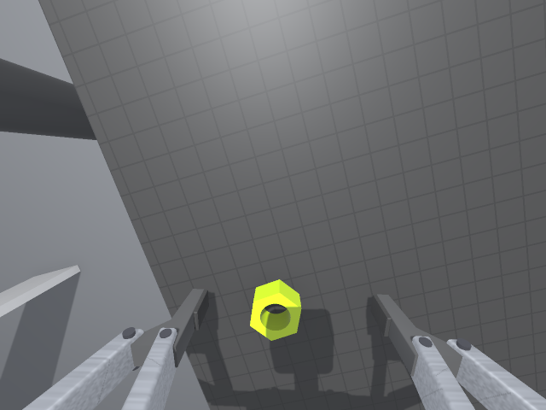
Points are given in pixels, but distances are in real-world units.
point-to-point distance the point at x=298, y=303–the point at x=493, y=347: 12 cm
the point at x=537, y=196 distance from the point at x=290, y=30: 15 cm
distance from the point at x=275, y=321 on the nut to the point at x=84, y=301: 149 cm
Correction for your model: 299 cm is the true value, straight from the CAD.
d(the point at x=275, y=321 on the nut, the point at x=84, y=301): 299 cm
